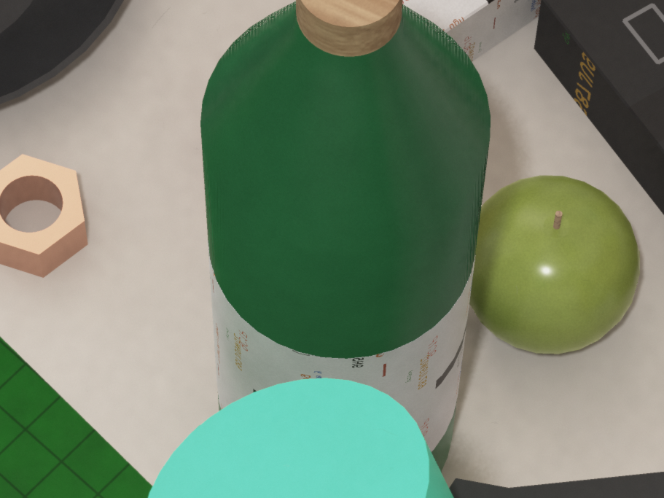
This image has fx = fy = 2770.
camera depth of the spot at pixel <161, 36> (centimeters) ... 112.3
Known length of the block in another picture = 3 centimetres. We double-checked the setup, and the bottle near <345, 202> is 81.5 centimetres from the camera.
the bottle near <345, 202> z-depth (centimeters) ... 81.5
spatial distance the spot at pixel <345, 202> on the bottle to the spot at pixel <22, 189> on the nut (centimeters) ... 29.8
